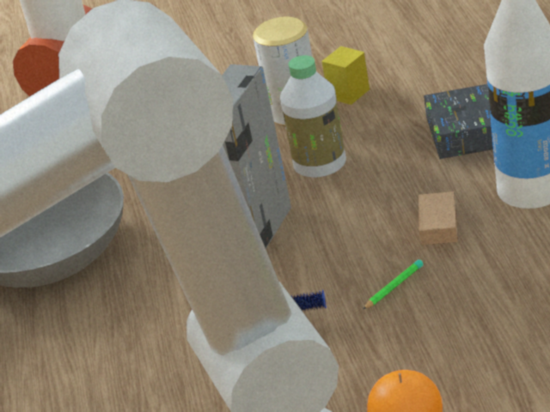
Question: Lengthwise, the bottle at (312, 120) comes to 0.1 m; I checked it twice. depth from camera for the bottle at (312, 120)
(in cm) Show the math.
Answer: Actual size = 10.0 cm, as given
Opposite edges: (299, 55), (322, 175)
Apparent size = sqrt((322 - 299)^2 + (175 - 55)^2) = 122 px
Focal length: about 1360 px
Distance = focal length * actual size / apparent size = 1360 * 10.0 / 122 = 111.5 cm
